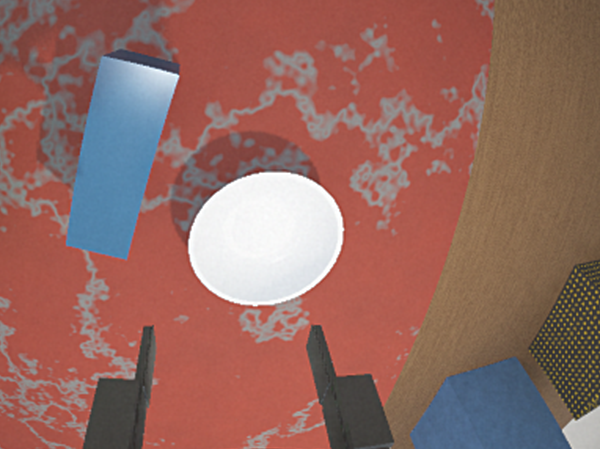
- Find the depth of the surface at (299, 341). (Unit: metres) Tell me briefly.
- Looks like 0.332 m.
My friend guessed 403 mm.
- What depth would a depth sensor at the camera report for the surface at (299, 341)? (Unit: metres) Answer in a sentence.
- I'd estimate 0.332 m.
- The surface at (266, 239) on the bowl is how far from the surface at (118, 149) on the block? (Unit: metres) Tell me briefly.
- Roughly 0.129 m in a straight line.
